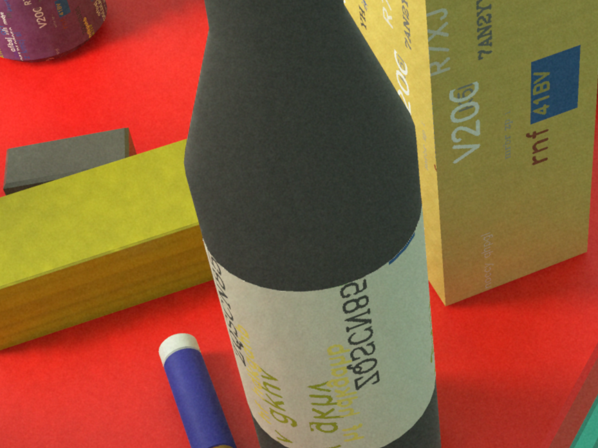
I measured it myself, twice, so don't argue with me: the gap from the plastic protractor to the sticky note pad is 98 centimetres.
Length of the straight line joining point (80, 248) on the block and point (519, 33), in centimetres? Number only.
18.1

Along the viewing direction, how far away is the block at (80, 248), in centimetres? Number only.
43.4

